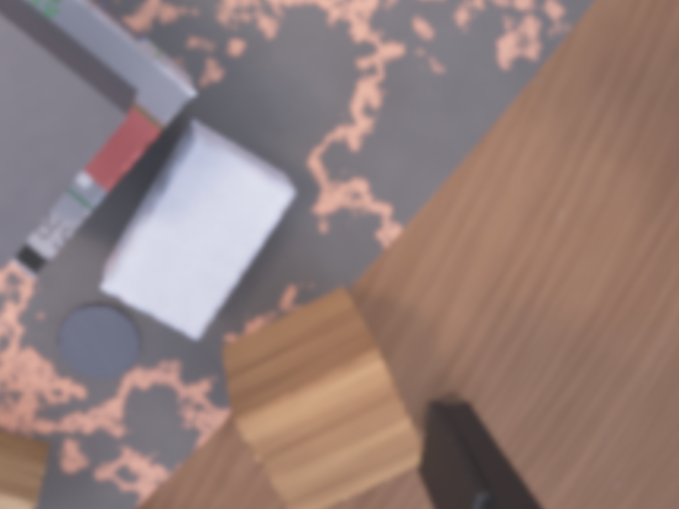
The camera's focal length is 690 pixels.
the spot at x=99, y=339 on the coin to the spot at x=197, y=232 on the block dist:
0.05 m
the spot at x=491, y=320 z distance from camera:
0.216 m
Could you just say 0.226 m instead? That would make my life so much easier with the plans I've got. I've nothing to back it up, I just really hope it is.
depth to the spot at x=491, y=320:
0.216 m
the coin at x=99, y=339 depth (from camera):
0.185 m
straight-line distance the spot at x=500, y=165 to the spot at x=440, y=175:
0.02 m
